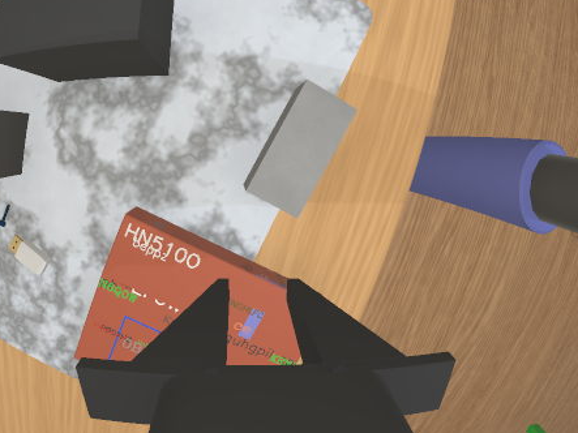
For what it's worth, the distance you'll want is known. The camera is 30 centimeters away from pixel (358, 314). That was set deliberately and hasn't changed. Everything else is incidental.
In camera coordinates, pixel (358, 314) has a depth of 30 centimeters.
